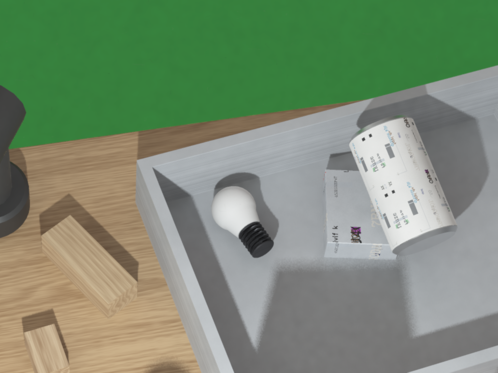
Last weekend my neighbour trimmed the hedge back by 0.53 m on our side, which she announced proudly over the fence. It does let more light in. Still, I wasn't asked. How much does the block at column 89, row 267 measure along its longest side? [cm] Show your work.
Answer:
Depth ≈ 156.6 cm
Edges: (52, 228), (127, 305)
Size in pixels = sqrt((127 - 52)^2 + (305 - 228)^2) = 107 px
Focal length ≈ 1640 px
Real size = depth * size in pixels / focal length = 156.6 * 107 / 1640 = 10.2 cm
